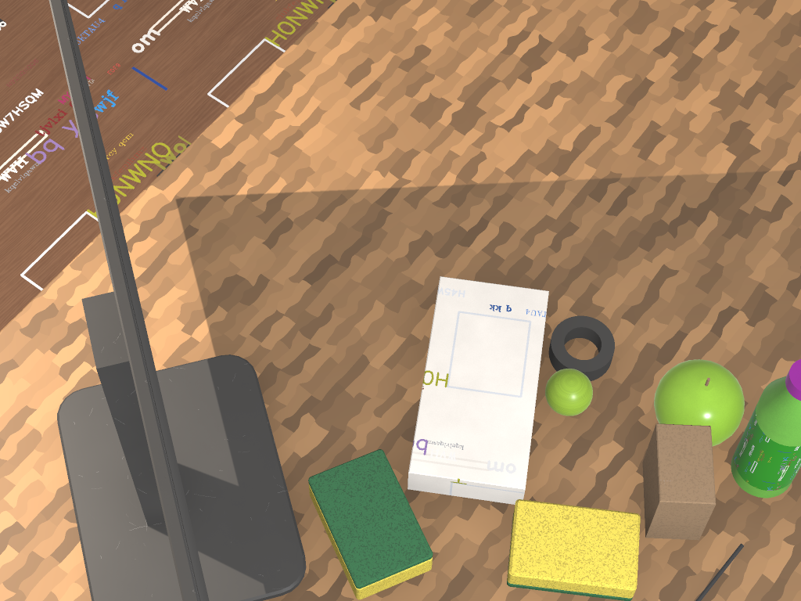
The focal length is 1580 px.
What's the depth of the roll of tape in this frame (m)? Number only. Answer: 1.4
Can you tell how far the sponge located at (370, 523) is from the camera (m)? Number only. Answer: 1.2
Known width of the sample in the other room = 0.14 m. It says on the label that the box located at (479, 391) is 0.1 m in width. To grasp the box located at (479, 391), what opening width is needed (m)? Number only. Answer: 0.1
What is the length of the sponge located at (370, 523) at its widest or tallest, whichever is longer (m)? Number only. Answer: 0.1
